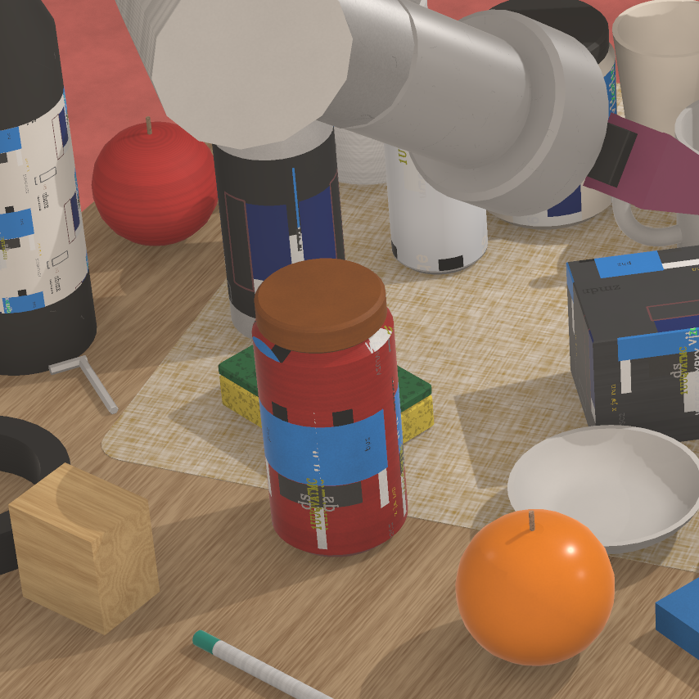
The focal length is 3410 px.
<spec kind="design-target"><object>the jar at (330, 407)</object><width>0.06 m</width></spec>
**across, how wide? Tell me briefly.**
I'd say 0.07 m.

